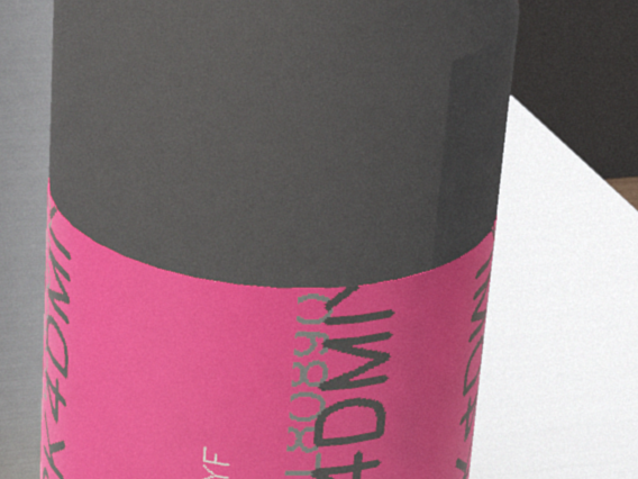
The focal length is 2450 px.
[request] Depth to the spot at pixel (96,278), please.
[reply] 394 millimetres
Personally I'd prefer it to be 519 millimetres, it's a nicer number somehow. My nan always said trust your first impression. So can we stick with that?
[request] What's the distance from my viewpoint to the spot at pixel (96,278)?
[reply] 394 millimetres
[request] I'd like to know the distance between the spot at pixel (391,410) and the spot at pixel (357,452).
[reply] 9 millimetres
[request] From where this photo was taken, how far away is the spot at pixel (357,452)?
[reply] 398 millimetres
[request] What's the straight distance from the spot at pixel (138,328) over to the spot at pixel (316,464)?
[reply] 36 millimetres
